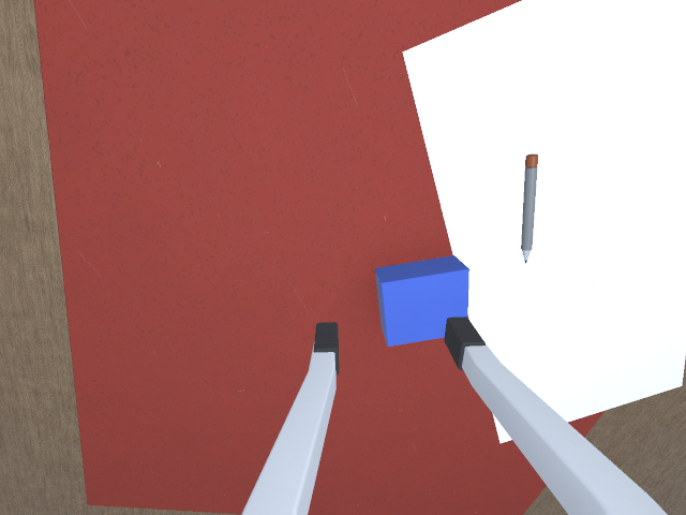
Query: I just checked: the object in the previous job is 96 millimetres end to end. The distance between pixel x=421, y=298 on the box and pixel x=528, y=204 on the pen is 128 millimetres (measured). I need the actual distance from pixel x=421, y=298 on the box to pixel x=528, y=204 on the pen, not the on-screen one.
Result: 128 millimetres
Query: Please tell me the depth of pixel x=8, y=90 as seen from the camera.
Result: 988 millimetres
